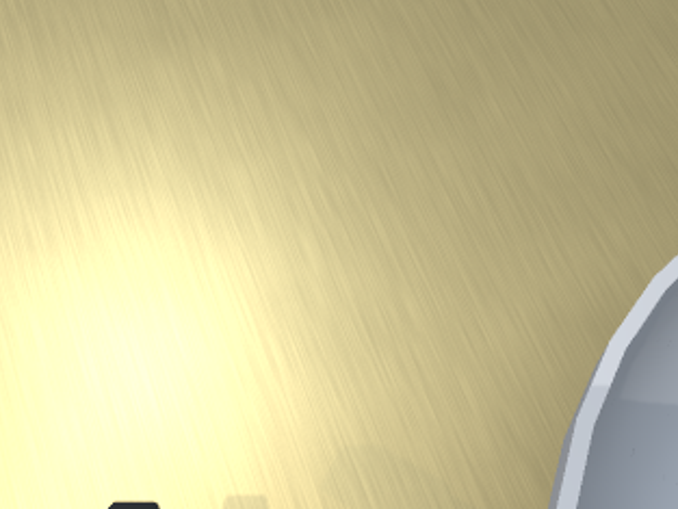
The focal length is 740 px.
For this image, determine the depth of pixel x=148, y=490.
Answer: 166 millimetres
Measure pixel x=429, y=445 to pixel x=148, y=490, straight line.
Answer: 64 millimetres
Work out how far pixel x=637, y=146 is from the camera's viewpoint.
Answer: 212 millimetres
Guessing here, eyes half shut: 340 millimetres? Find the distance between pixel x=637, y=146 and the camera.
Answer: 212 millimetres
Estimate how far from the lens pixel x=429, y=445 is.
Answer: 172 millimetres
